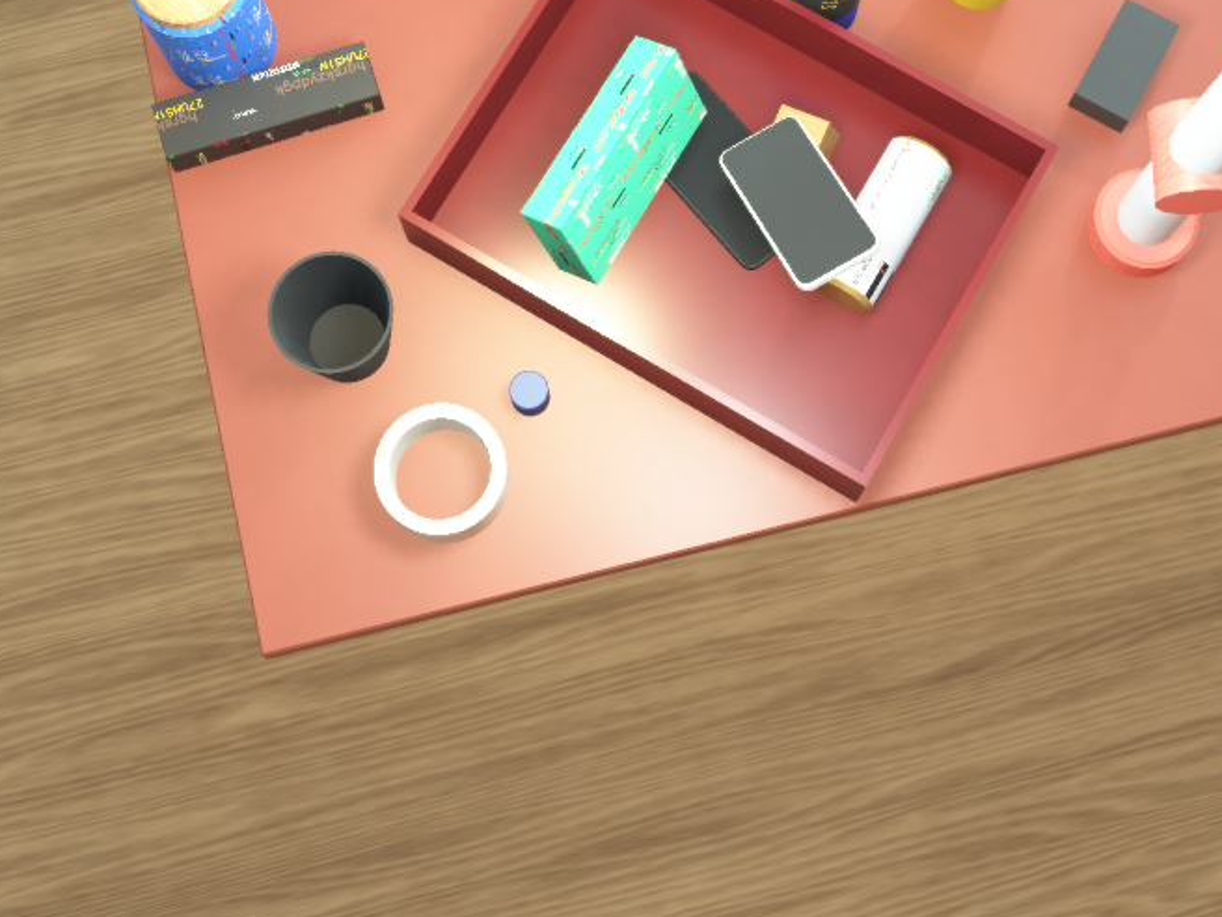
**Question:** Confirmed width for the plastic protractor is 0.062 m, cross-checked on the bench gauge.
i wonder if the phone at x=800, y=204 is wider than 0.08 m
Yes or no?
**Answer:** No

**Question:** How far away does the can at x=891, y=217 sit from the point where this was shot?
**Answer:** Looks like 1.62 m.

